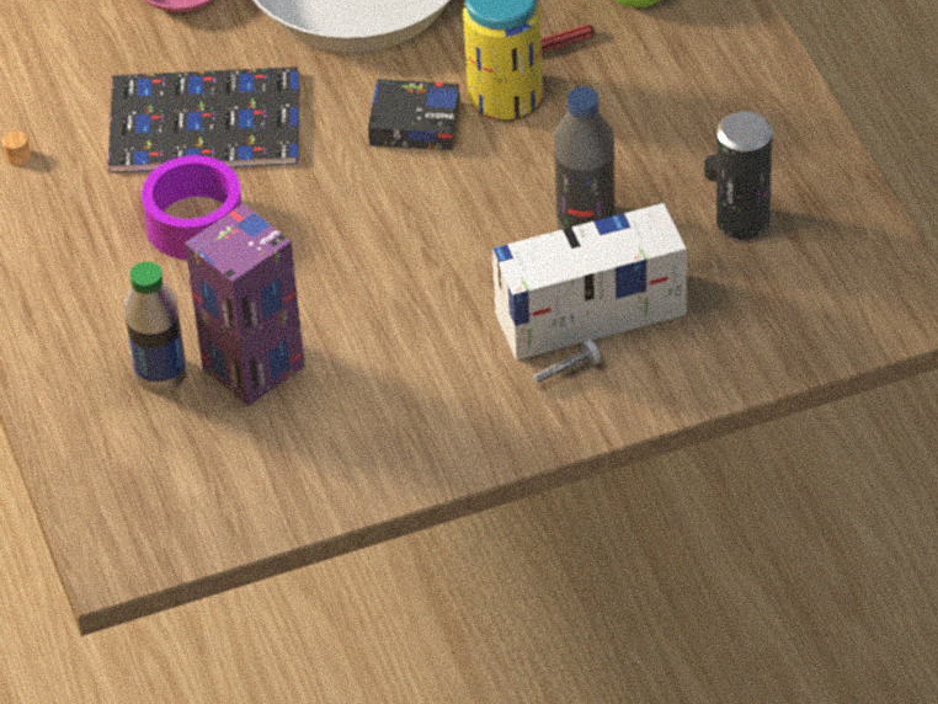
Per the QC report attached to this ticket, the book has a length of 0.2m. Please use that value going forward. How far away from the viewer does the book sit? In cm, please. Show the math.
Real size ≈ 20.0 cm (your figure)
Edges: (110, 124), (297, 115)
Size in pixels = √((297 - 110)² + (124 - 115)²) = 187 px
Focal length ≈ 3850 px
Depth = focal length · real size / size in pixels = 3850 · 20.0 / 187 = 411.8 cm
